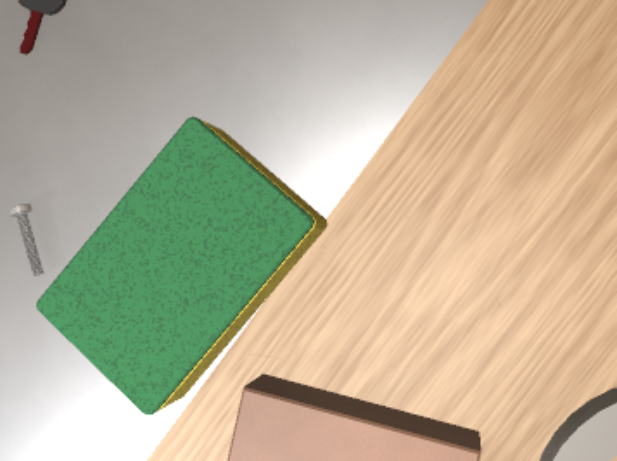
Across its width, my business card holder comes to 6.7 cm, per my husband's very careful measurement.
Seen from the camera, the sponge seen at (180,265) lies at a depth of 33.5 cm.
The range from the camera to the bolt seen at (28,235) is 38.5 cm.
